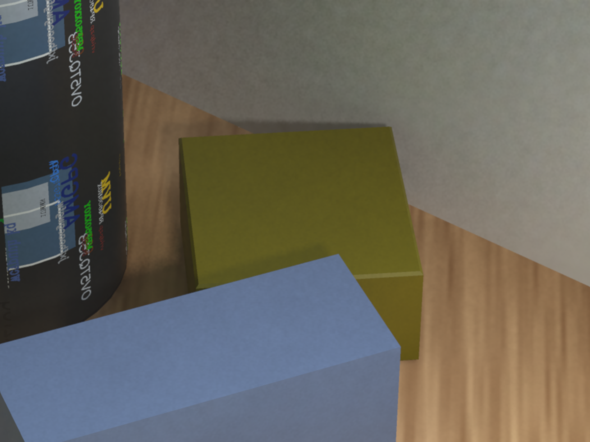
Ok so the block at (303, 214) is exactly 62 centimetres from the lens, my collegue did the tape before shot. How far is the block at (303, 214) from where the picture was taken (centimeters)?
62
